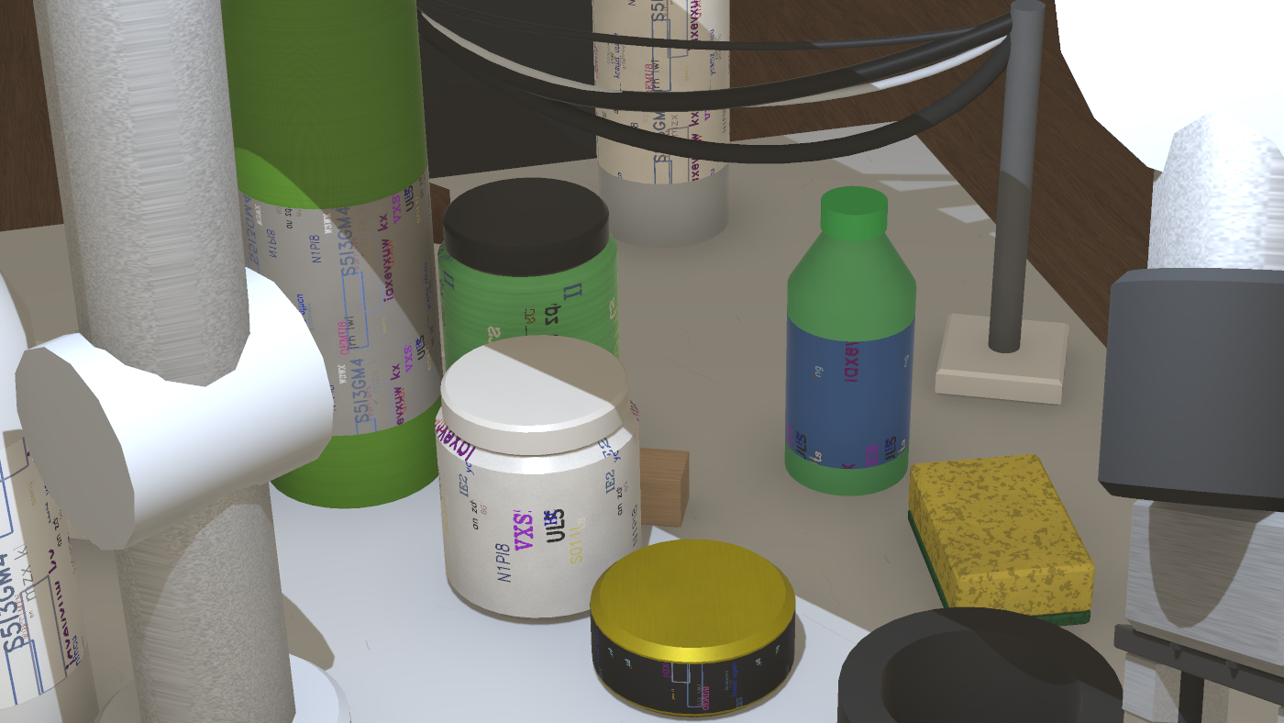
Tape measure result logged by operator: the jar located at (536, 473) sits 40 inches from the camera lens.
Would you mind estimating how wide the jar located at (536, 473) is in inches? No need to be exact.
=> 4 inches
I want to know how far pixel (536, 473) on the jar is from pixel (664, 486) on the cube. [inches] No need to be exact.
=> 5 inches
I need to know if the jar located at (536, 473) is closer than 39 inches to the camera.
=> no
